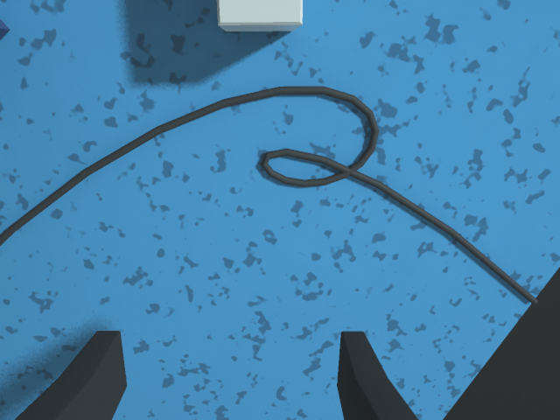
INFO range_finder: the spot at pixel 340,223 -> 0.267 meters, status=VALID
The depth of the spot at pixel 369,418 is 0.111 meters.
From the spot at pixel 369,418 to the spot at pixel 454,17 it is 0.211 meters.
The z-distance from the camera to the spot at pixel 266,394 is 0.311 meters.
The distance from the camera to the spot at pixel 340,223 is 0.267 meters.
